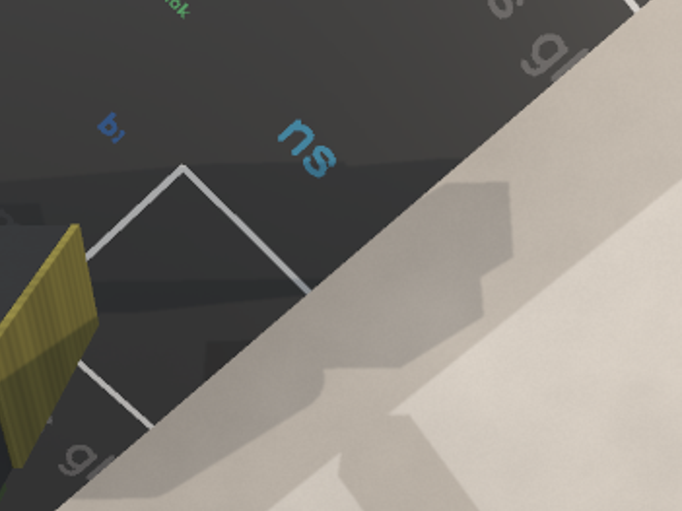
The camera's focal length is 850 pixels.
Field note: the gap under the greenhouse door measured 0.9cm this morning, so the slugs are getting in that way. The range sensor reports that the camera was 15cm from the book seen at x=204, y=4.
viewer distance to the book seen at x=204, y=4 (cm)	15
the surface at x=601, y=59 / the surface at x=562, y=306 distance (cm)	5.9
